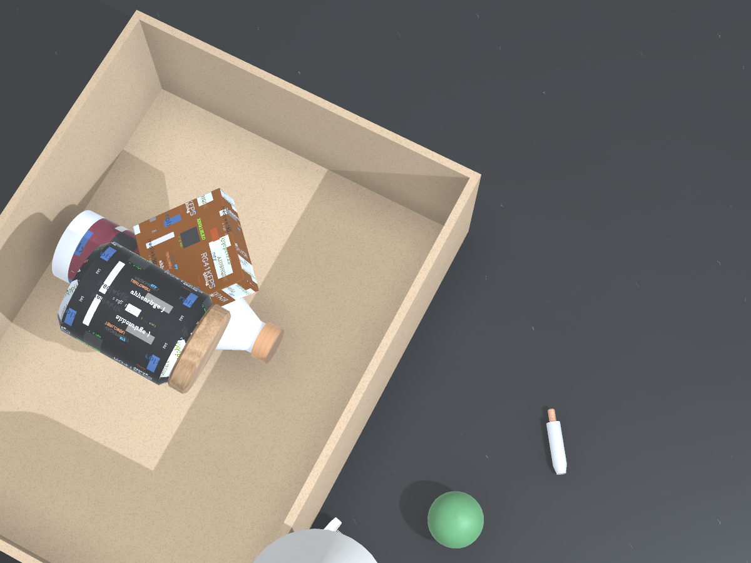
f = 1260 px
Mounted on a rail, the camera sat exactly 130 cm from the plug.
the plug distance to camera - 130 cm
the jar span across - 9.5 cm
